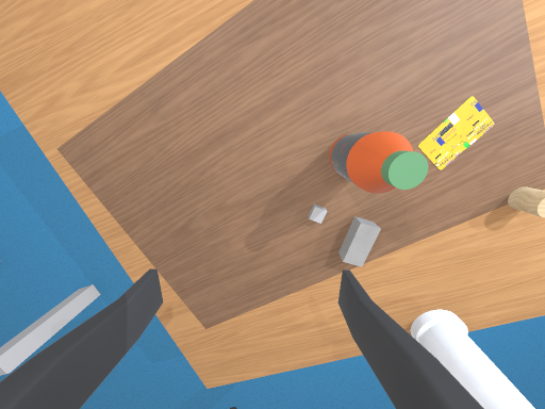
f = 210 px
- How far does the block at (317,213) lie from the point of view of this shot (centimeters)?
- Approximately 32 cm
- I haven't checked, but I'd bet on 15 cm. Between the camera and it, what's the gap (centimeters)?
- Approximately 32 cm
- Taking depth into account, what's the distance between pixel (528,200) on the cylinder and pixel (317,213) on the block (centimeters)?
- Approximately 29 cm
